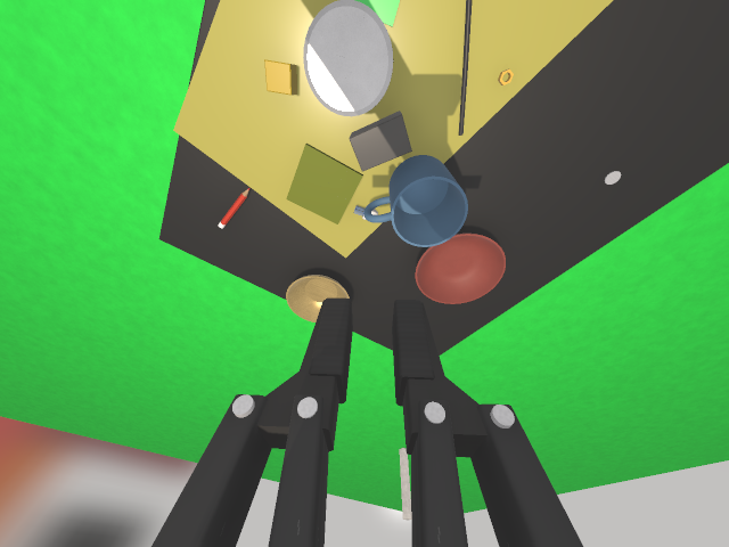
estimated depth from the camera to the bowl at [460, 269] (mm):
456
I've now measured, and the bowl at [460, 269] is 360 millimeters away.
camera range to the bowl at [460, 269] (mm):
360
